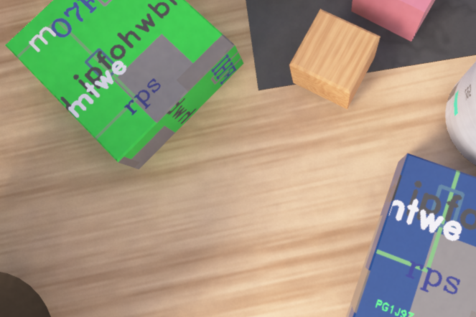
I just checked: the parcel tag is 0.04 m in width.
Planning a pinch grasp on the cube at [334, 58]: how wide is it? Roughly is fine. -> Maybe 0.03 m.
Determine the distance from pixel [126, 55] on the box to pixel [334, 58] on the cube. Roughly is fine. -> Estimated: 0.1 m.
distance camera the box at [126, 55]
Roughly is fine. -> The box at [126, 55] sits about 0.23 m away.
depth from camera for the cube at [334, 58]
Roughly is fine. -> Depth: 0.22 m.
